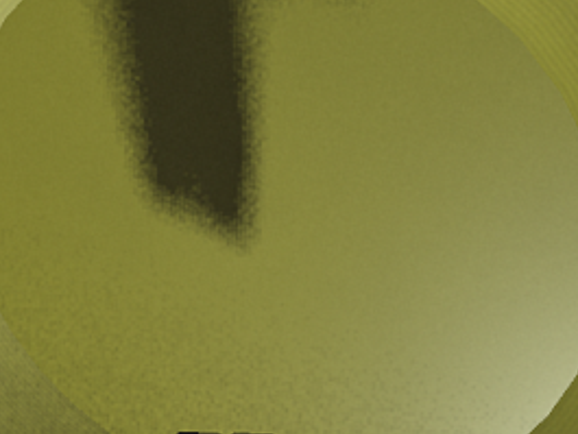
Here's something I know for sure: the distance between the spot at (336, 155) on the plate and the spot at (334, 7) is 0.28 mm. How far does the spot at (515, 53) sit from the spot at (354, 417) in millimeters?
~72 mm
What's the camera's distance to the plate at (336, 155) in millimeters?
~142 mm
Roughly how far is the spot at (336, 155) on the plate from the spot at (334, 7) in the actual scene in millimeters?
About 23 mm, going by the photo. Is 0.28 mm a typo?
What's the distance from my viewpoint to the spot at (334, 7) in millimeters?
~131 mm
